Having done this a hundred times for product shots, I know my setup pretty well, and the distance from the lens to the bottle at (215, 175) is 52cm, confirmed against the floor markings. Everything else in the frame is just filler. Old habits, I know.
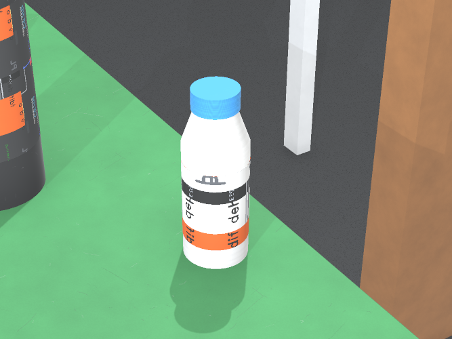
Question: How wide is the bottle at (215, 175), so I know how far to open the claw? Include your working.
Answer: Depth: about 52.0 cm (from the question)
Edges: (181, 172), (249, 172)
Size in the image = 249 - 181 = 68 px
Focal length: about 920 px
True size = depth * size in the image / focal length = 52.0 * 68 / 920 = 3.8 cm
